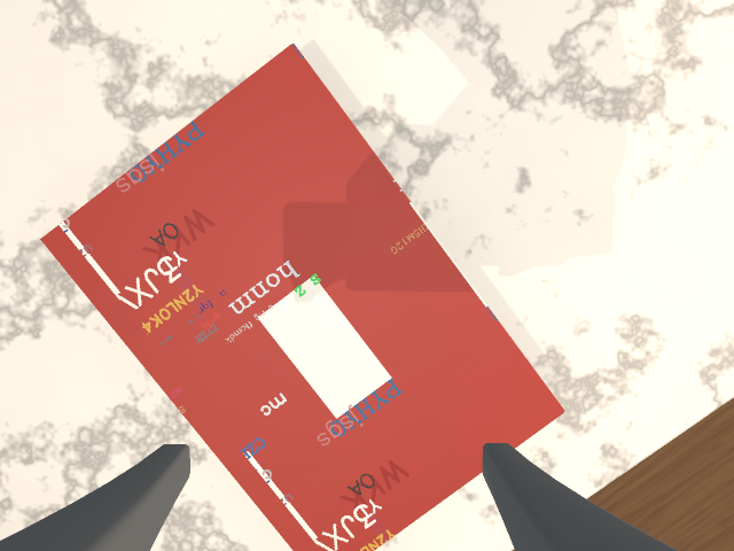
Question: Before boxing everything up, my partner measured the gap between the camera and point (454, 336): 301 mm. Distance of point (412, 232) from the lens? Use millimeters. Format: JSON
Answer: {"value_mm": 295}

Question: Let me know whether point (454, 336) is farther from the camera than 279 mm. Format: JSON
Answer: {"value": true}

